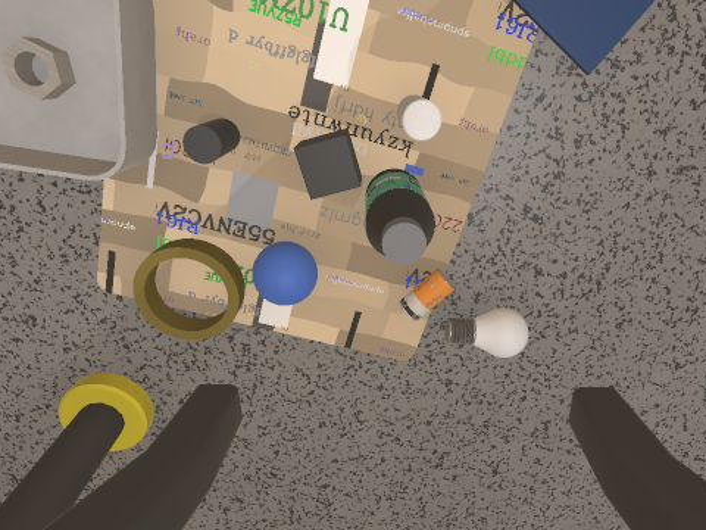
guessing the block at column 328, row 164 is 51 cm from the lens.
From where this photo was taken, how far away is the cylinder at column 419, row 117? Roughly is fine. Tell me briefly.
33 cm from the camera.
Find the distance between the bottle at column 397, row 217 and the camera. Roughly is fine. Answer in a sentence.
The bottle at column 397, row 217 sits about 32 cm away.
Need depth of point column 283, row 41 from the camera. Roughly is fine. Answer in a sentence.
Point column 283, row 41 sits about 38 cm away.
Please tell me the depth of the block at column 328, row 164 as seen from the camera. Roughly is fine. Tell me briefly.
About 37 cm from the camera.
